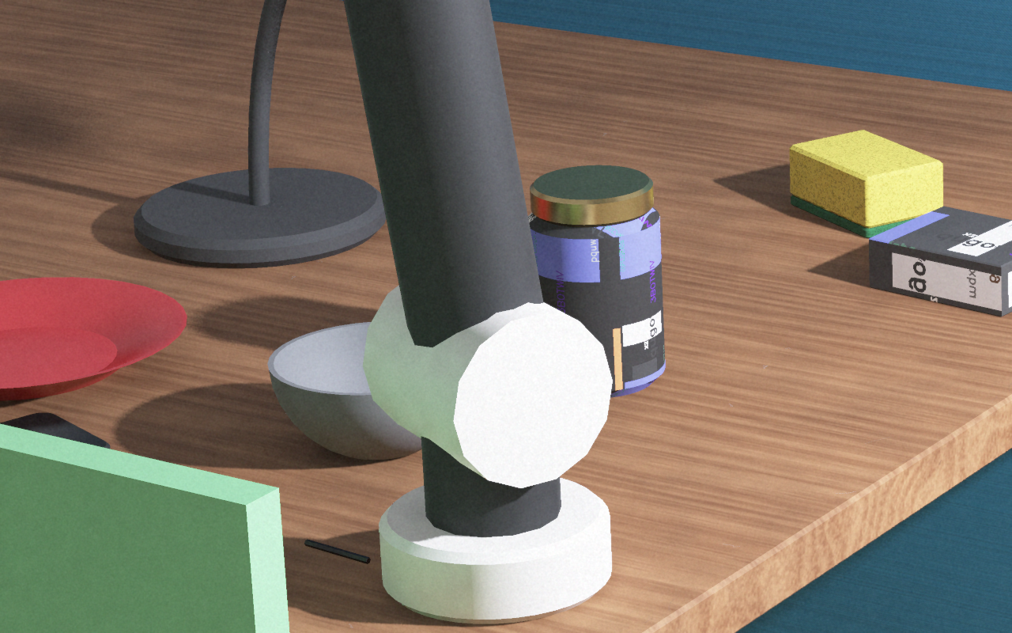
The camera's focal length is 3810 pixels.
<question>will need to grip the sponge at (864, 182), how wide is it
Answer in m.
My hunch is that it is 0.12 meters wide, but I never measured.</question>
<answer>0.1</answer>
